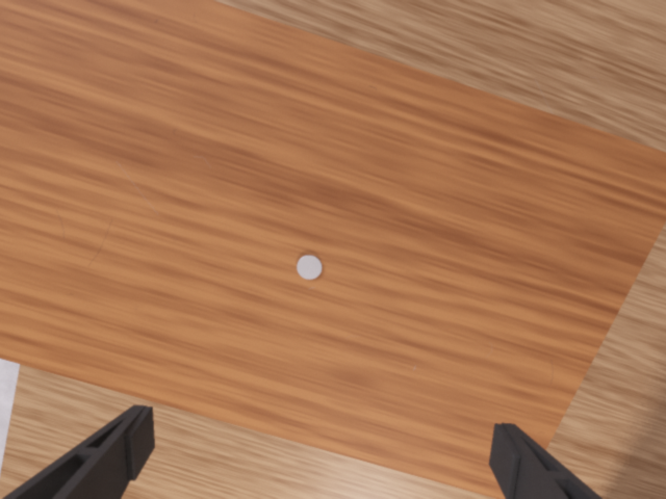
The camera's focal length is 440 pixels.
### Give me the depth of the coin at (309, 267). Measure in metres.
0.323 m

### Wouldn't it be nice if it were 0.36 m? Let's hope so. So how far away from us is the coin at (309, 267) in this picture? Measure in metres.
0.323 m

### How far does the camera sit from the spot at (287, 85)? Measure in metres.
0.293 m

